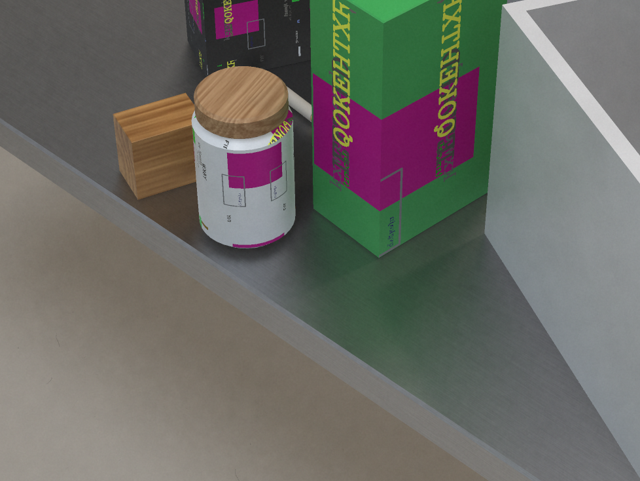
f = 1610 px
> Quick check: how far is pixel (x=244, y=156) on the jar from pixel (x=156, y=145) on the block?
93 millimeters.
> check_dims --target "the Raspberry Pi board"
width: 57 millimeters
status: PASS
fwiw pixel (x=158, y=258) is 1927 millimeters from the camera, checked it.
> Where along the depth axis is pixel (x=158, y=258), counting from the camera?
1927 millimeters.
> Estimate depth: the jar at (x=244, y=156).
947 millimeters.
